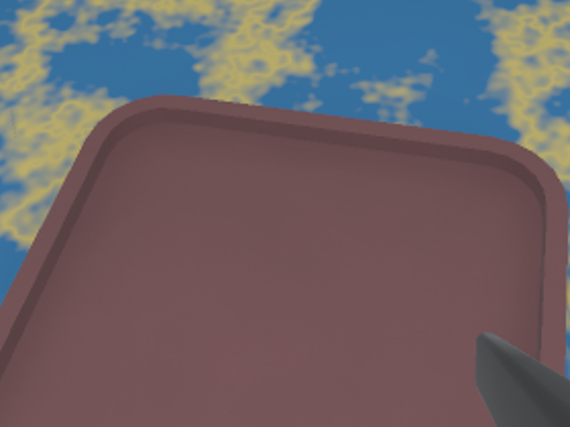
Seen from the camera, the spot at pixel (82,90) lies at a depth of 30 cm.
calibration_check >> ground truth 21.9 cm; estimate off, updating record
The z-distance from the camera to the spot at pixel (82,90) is 21.9 cm.
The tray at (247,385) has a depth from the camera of 16.6 cm.
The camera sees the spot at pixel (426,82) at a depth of 21.3 cm.
